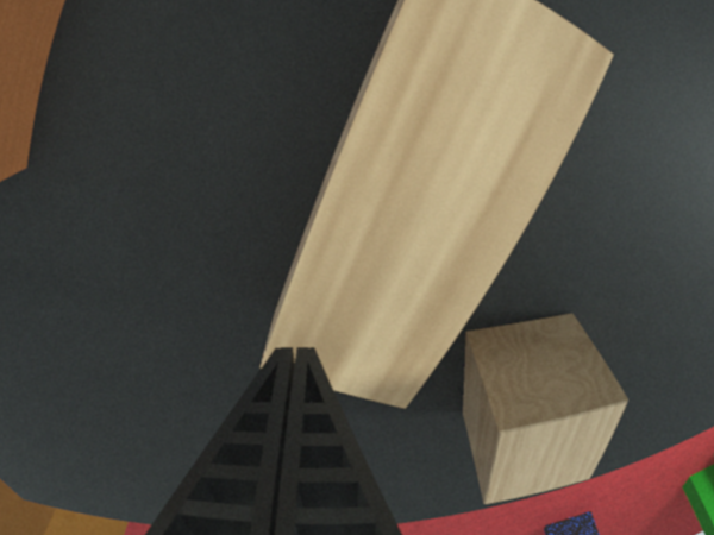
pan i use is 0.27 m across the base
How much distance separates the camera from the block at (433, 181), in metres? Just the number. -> 0.08
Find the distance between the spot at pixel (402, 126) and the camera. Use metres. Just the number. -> 0.07
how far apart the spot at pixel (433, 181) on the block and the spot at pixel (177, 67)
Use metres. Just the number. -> 0.07
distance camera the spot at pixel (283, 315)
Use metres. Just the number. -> 0.09
